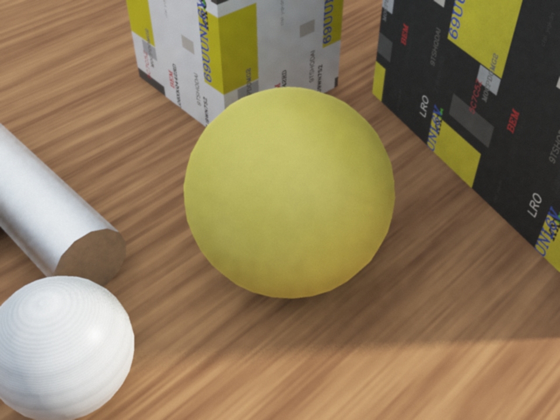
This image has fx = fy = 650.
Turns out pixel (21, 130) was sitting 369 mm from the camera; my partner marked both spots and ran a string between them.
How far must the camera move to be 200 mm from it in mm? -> 169 mm
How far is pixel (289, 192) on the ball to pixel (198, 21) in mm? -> Around 137 mm
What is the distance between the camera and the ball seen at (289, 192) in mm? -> Around 225 mm
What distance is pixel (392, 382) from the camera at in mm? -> Around 253 mm
